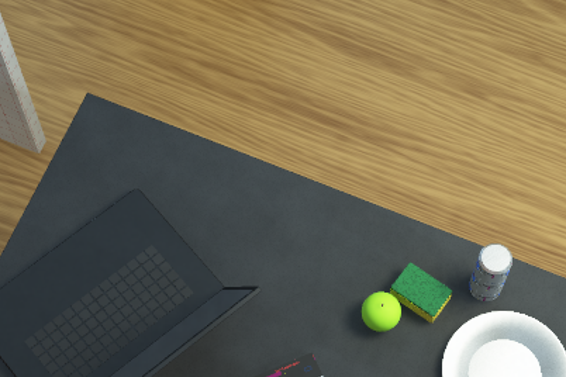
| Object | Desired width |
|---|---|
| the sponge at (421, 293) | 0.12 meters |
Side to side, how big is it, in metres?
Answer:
~0.09 m.
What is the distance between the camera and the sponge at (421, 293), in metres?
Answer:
~2.33 m.
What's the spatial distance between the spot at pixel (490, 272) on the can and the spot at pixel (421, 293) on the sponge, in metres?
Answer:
~0.14 m.
